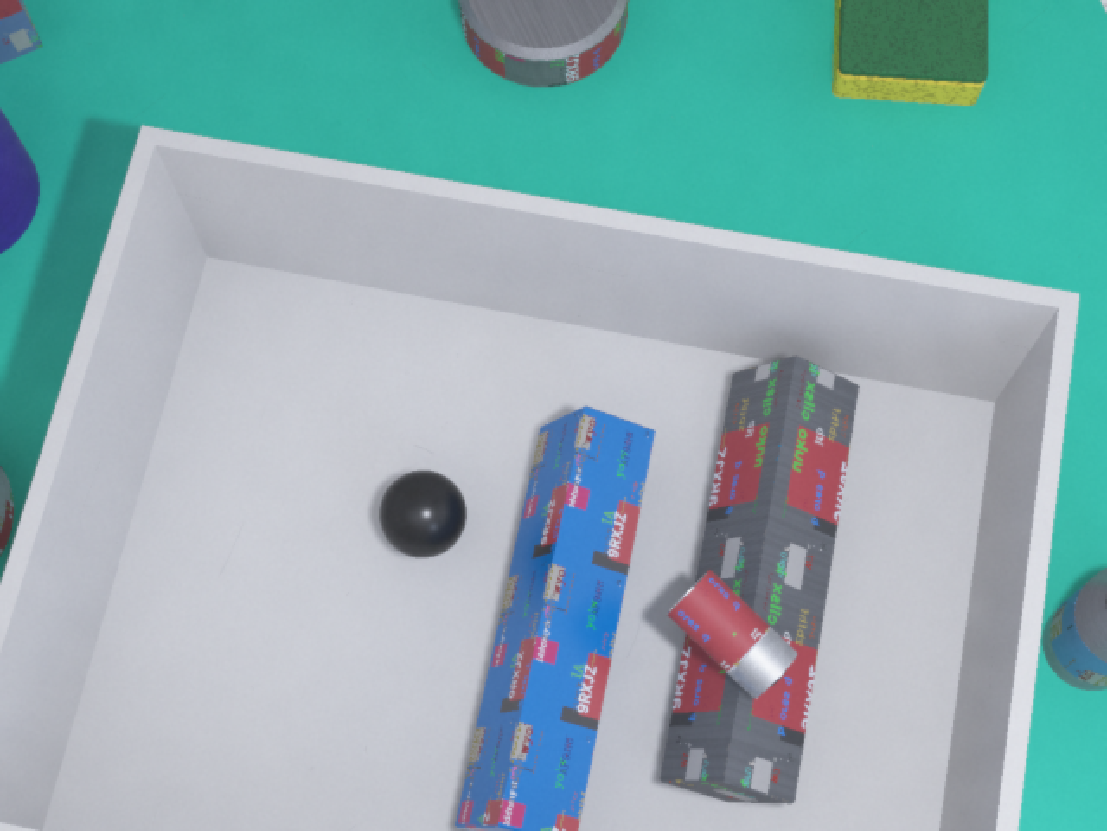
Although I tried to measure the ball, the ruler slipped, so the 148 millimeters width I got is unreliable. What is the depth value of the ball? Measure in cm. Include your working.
Real size: about 3.8 cm
Opposite edges: (392, 544), (453, 483)
Apparent size = sqrt((453 - 392)^2 + (544 - 483)^2) = 86 px
Focal length: about 1800 px
Distance from the camera = focal length * real size / apparent size = 1800 * 3.8 / 86 = 79.5 cm
